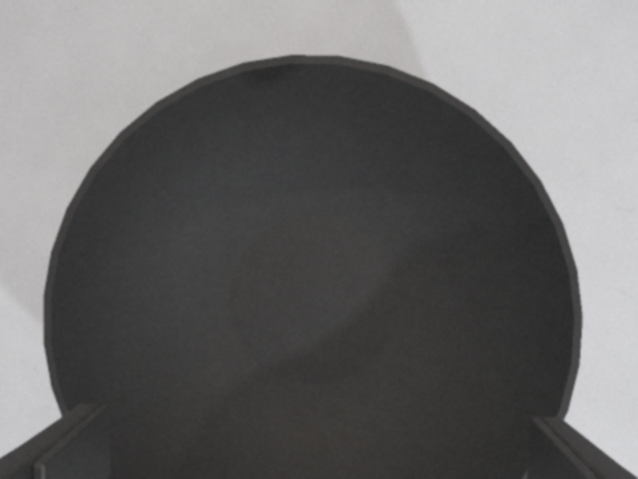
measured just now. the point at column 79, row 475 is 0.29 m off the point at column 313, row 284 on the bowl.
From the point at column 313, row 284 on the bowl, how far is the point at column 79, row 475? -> 0.29 m
